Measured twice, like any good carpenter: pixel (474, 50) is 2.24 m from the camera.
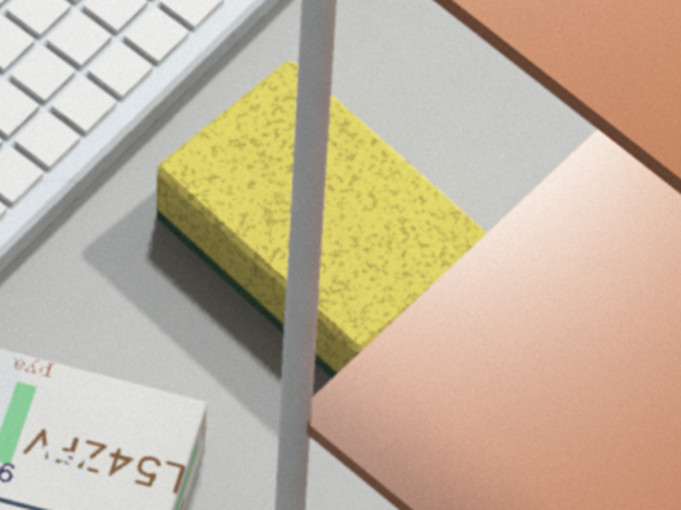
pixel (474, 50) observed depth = 2.24 m
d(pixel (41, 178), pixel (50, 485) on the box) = 0.13 m
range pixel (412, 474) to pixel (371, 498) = 0.31 m
